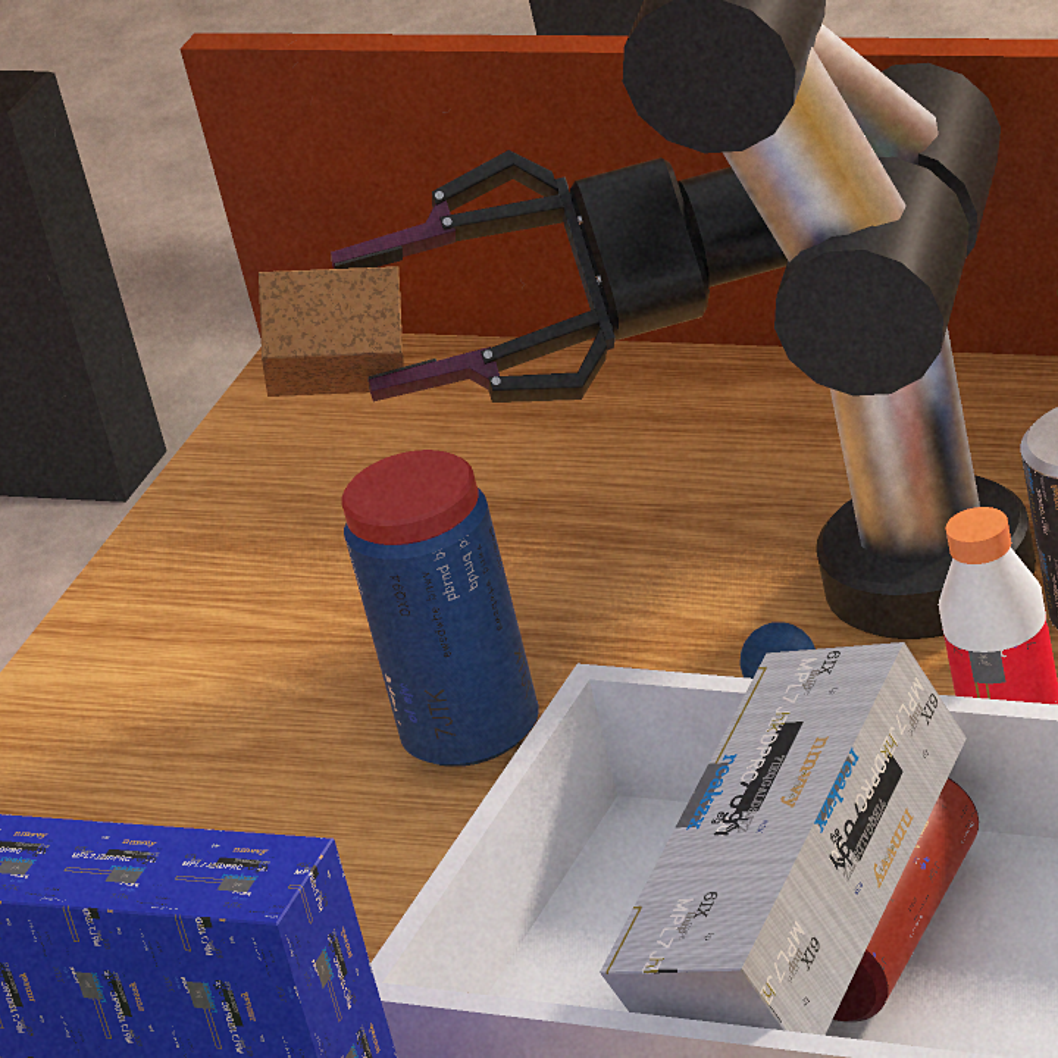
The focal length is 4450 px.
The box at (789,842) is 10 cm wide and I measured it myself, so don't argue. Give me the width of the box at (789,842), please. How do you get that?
True size = 10.0 cm (your figure)
So the width is 10.0 cm.
